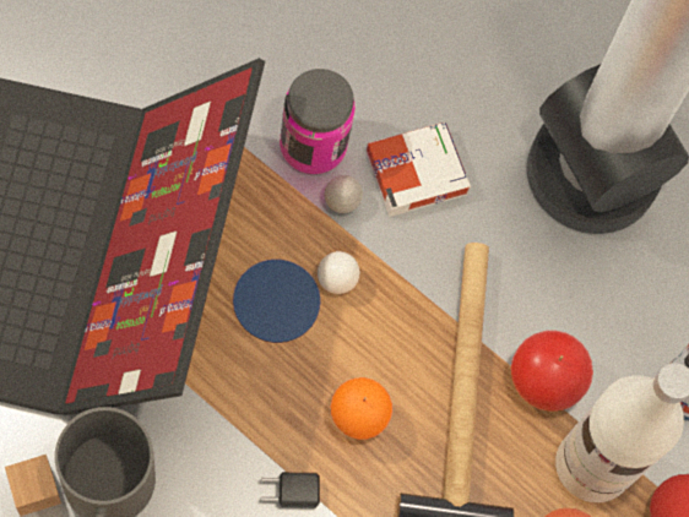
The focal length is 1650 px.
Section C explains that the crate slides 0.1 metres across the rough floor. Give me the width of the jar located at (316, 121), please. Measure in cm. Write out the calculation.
Depth ≈ 165.6 cm
Opposite edges: (284, 114), (351, 128)
Size in pixels = √((351 - 284)² + (128 - 114)²) = 68 px
Actual size = depth × size in pixels / focal length = 165.6 × 68 / 1650 = 6.8 cm
